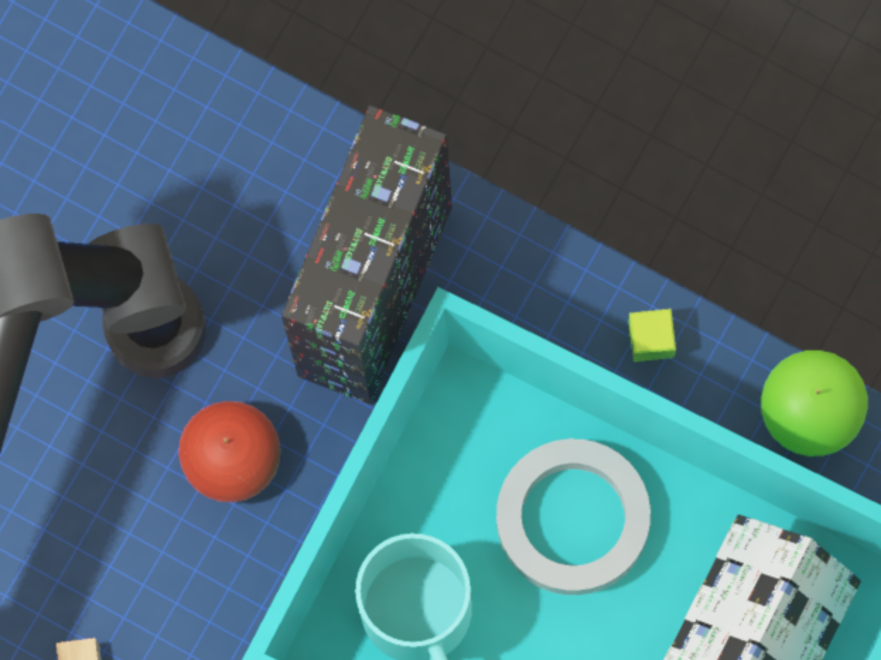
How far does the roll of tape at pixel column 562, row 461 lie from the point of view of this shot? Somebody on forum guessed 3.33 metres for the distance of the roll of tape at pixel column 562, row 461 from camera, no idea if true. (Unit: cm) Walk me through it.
Real span ≈ 11.1 cm
Edge pixels: (497, 517), (649, 517)
Apparent span = 649 − 497 = 152 px
Focal length ≈ 4020 px
Distance from the camera = focal length × real span / apparent span = 4020 × 11.1 / 152 = 293.6 cm
